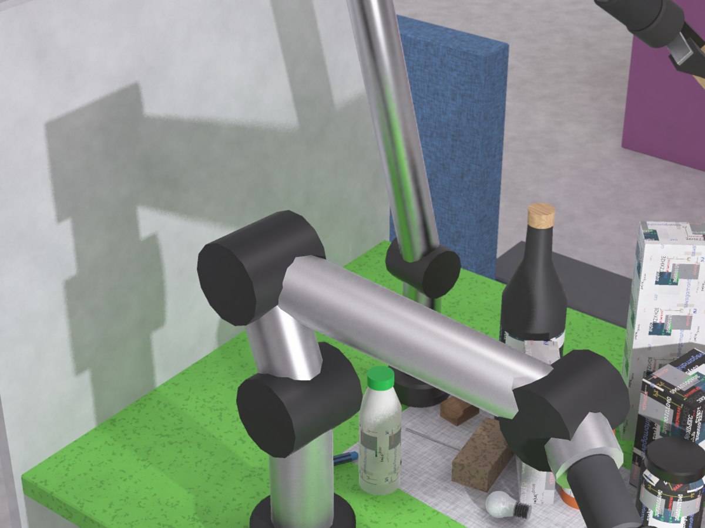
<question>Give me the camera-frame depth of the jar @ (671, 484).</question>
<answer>The jar @ (671, 484) sits about 1.41 meters away.</answer>
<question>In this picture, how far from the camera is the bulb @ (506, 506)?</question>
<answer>Around 1.51 meters.</answer>
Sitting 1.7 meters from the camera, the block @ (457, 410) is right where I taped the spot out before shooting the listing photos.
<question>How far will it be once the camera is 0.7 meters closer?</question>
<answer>Going by the figure you gave, it's 1 meter.</answer>
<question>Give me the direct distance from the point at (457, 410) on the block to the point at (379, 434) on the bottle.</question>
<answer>Straight line: 0.18 meters.</answer>
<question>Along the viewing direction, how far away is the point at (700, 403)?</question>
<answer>The depth is 1.49 meters.</answer>
